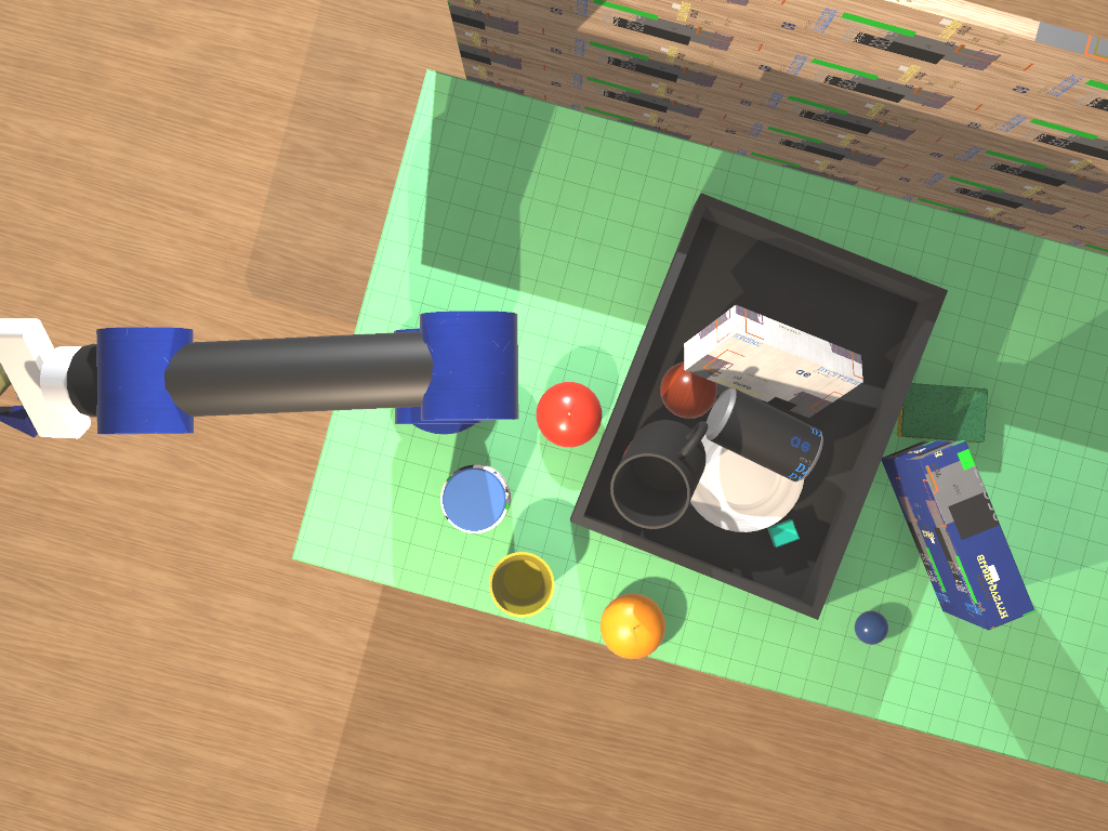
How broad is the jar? Around 8 cm.
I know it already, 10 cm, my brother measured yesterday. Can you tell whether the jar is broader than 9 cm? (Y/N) Y.
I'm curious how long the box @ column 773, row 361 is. Around 25 cm.
